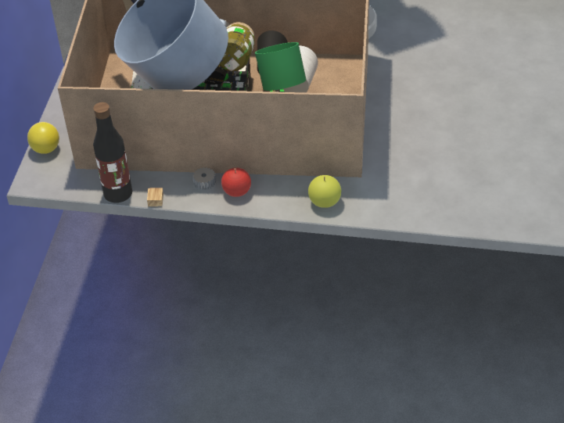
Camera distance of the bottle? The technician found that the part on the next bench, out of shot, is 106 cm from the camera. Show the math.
True size ≈ 5.7 cm
Edge pixels: (96, 155), (124, 149)
Size in the image = √((124 − 96)² + (155 − 149)²) = 29 px
Focal length ≈ 1200 px
Distance from the camera = focal length × true size / size in the image = 1200 × 5.7 / 29 = 235.9 cm
